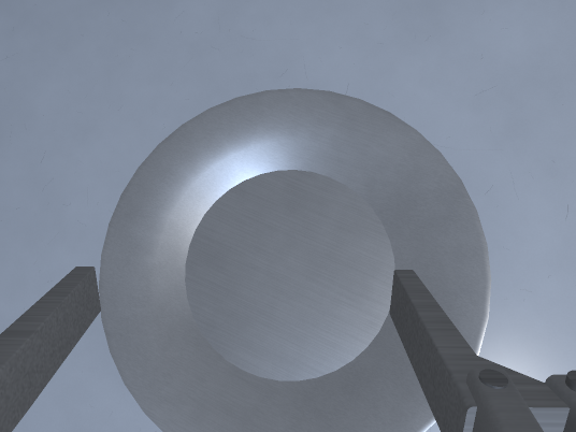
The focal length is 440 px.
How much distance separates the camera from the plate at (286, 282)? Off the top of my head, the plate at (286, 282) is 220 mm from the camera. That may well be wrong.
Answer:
Maybe 264 mm.
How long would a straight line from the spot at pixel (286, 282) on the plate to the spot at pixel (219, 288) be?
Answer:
That's roughly 41 mm.
